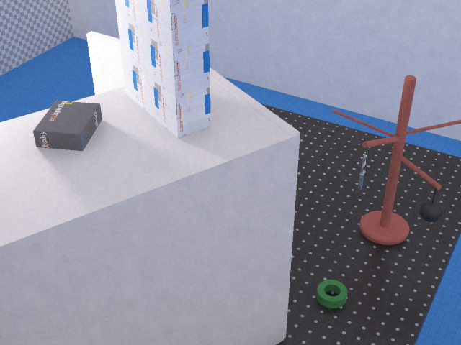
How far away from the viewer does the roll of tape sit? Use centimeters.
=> 124.7 centimetres.
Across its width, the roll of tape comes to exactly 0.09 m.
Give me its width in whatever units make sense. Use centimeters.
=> 9 centimetres.
